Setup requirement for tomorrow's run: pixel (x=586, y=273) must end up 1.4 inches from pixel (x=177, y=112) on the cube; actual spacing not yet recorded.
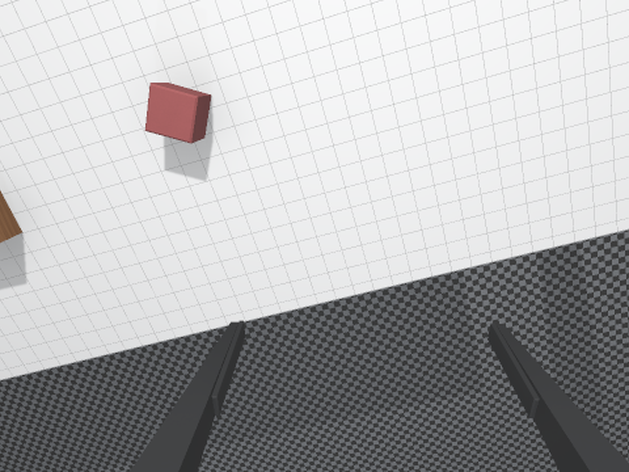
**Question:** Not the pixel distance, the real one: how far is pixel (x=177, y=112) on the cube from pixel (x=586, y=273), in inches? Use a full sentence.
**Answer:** The vector from pixel (x=177, y=112) on the cube to pixel (x=586, y=273) has a length of 46.9 inches.

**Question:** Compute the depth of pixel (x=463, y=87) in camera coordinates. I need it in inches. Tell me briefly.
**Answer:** The camera depth at pixel (x=463, y=87) is 11.7 inches.

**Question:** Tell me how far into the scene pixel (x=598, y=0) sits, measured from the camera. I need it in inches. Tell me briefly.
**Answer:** The camera is separated from pixel (x=598, y=0) by 10.6 inches.

